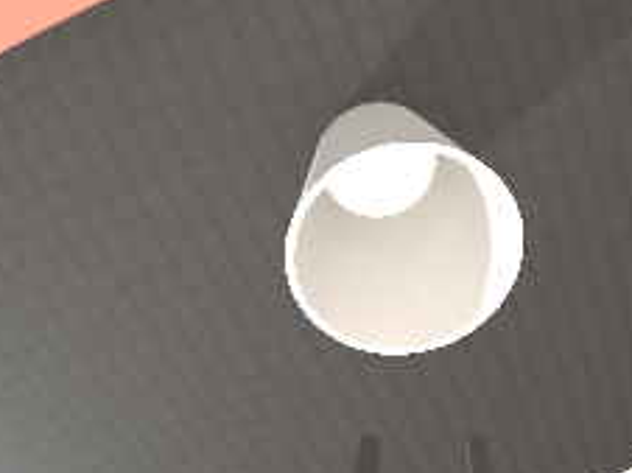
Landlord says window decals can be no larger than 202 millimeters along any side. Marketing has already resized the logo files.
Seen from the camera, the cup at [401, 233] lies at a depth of 341 millimeters.
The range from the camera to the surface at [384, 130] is 261 millimeters.
